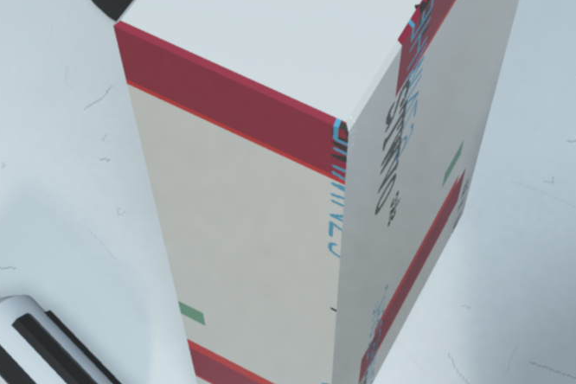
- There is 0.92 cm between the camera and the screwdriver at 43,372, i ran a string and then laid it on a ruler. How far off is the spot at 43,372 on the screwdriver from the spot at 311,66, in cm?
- 15.6 cm.
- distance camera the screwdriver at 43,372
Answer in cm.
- Roughly 28 cm. The 0.92 cm figure must have the wrong number or unit.
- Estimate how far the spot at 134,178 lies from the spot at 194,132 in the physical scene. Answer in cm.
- 16.6 cm.
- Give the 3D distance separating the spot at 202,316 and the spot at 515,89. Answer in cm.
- 15.3 cm.
